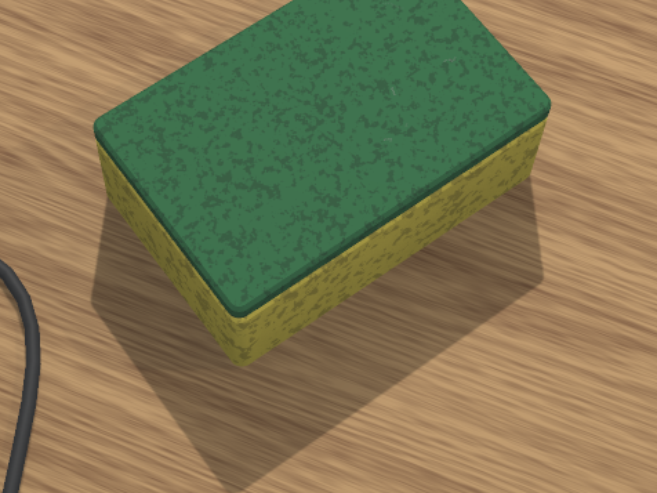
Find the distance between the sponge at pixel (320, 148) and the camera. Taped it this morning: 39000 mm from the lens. About 416 mm, going by the photo. Is 39000 mm a typo?
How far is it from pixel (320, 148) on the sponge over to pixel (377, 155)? Estimated: 15 mm.
